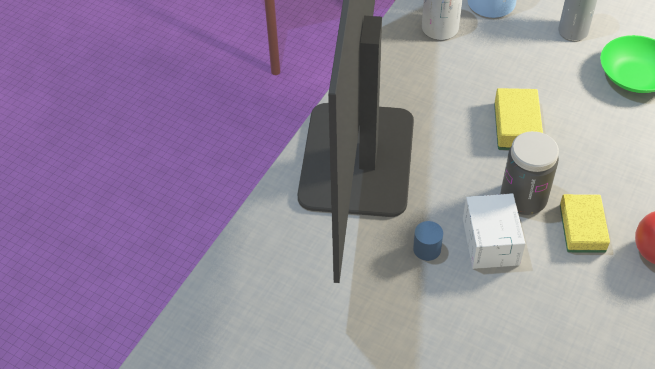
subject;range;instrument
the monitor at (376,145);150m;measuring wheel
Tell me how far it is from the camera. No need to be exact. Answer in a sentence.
Roughly 1.5m. The 150m figure must have the wrong number or unit.
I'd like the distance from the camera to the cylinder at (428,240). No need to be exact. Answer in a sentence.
The depth is 1.4m.
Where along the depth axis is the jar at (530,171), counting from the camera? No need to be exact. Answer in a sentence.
That's 1.4m.
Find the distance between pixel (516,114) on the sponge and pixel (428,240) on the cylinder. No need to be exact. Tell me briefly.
Looks like 0.3m.
